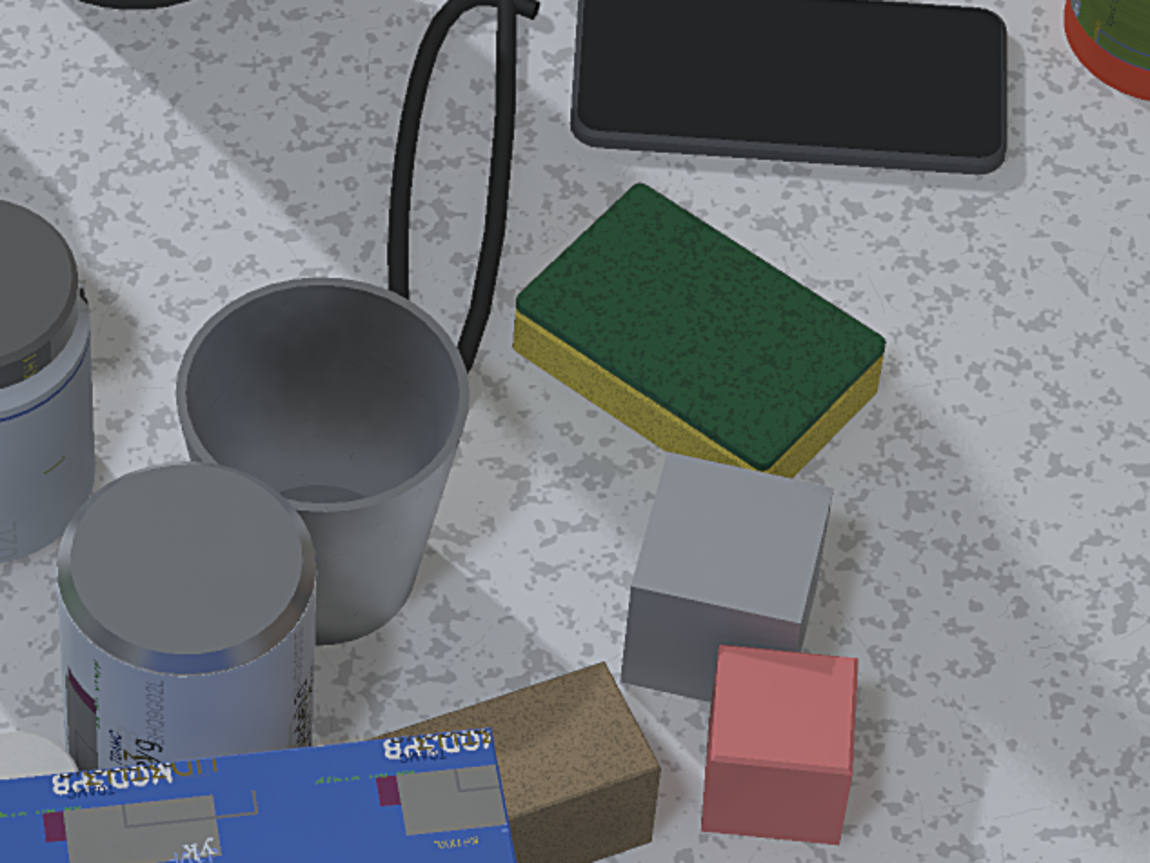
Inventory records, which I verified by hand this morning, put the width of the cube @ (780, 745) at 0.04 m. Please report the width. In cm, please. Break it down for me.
True span: about 4.0 cm, as given
Answer: 4.0 cm
